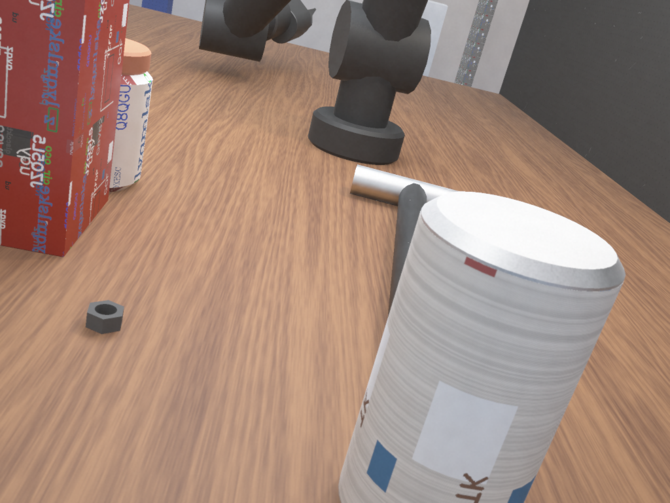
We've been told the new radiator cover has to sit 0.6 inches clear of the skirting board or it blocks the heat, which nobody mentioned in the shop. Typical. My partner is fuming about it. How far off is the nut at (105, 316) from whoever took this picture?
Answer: The nut at (105, 316) sits about 12.4 inches away.
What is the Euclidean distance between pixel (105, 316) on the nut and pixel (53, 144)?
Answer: Roughly 3.9 inches.
